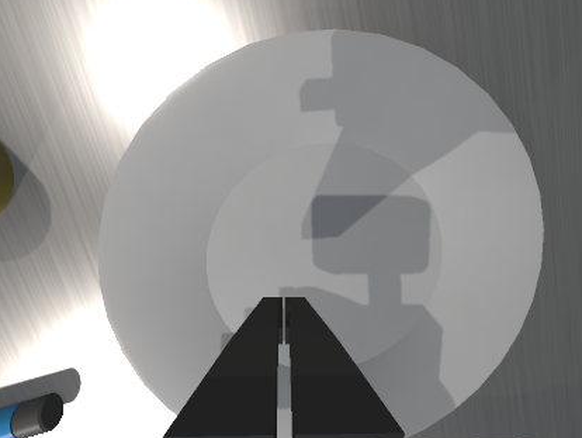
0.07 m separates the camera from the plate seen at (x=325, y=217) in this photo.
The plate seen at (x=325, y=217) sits 0.07 m from the camera.
